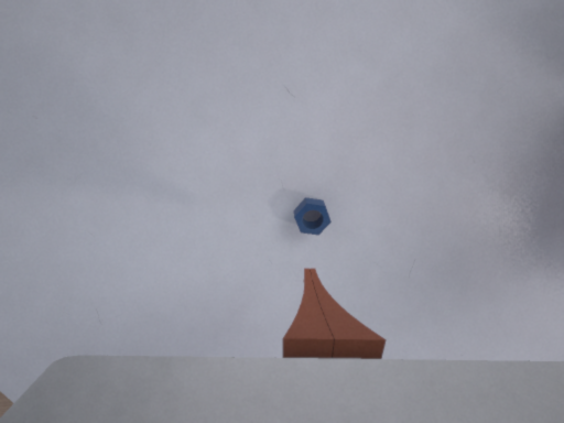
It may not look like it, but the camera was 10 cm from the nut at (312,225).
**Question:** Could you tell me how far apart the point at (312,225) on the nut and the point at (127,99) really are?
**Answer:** approximately 8 cm

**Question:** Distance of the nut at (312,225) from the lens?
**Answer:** 10 cm

